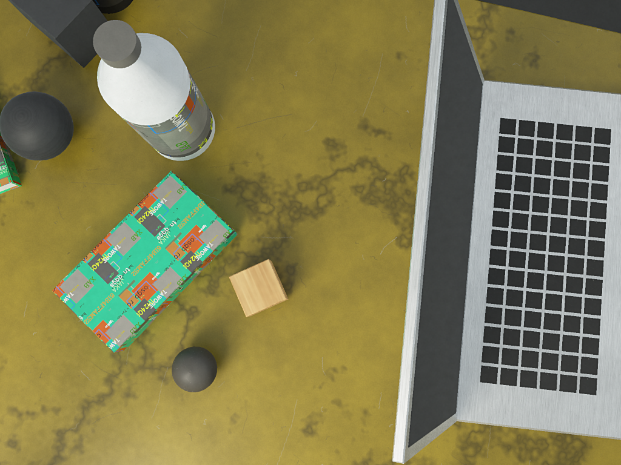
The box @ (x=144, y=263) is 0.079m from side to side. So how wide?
0.079m
